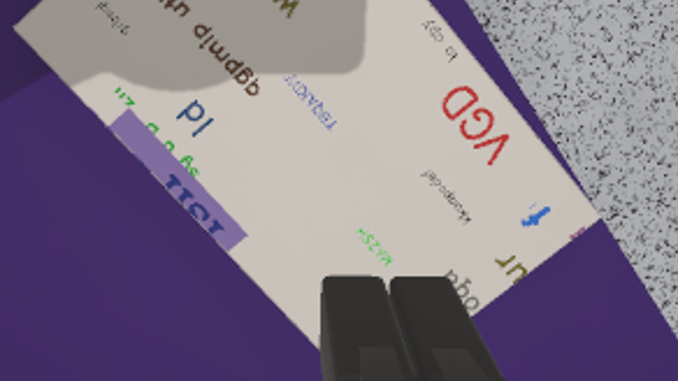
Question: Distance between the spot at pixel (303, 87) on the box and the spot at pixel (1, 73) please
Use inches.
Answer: About 5.1 inches

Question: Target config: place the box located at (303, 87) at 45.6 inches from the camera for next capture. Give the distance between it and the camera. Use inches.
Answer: About 9.9 inches

